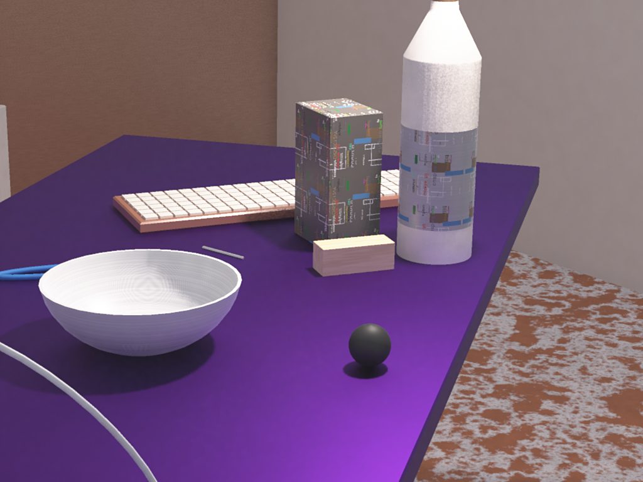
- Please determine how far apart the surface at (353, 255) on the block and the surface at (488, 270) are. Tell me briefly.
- Looks like 0.16 m.
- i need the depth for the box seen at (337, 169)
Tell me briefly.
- Maybe 1.55 m.
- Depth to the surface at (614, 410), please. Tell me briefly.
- 3.27 m.
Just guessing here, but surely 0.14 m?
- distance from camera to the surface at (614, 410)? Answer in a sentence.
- I'd estimate 3.27 m.
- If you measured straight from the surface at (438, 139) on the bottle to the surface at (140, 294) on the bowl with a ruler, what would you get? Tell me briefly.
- About 0.38 m, straight-line.
